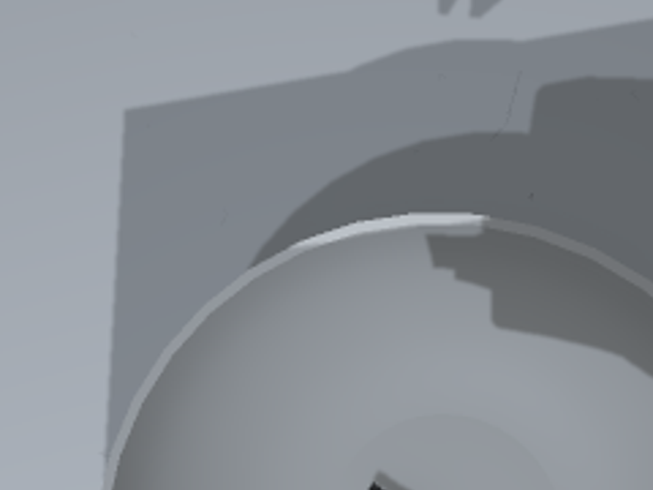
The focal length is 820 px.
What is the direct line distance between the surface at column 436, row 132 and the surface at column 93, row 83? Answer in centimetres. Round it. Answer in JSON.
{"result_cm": 13}
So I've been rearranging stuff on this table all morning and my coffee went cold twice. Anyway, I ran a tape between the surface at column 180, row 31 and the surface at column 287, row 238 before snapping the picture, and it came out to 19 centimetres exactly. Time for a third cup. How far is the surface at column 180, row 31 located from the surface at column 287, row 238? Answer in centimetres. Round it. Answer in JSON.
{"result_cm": 19}
